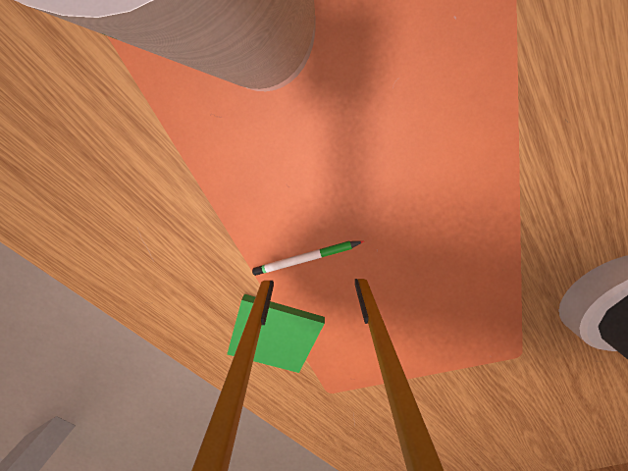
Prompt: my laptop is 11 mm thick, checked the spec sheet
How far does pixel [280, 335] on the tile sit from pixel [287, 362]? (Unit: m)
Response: 0.041 m

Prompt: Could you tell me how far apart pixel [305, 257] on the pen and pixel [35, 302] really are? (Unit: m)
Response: 2.11 m

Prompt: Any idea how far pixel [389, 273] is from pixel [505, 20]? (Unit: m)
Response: 0.171 m

